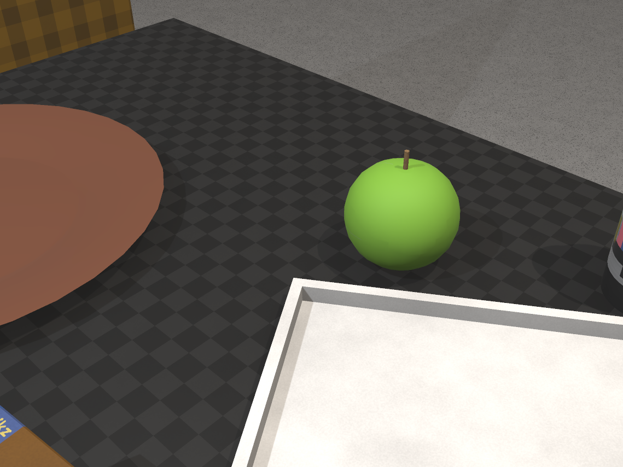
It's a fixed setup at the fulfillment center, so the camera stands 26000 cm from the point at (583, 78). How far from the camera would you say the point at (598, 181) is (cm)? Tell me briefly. The depth is 215.9 cm.
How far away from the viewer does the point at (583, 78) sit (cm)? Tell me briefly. About 275.7 cm, going by the photo. Is 26000 cm a typo?
